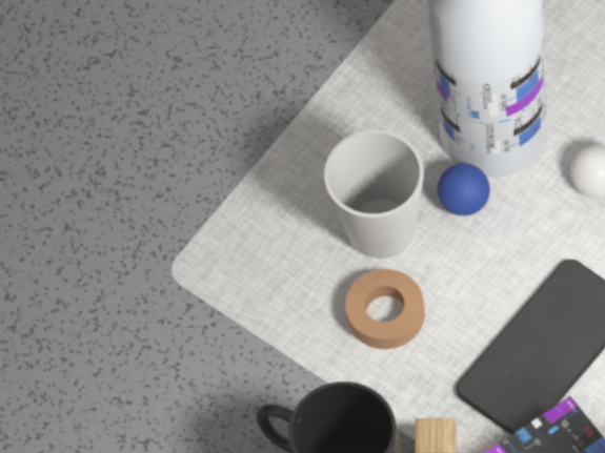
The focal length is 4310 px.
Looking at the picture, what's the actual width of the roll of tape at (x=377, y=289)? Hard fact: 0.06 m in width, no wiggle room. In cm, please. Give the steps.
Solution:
True span ≈ 6.0 cm (as stated)
Answer: 6.0 cm
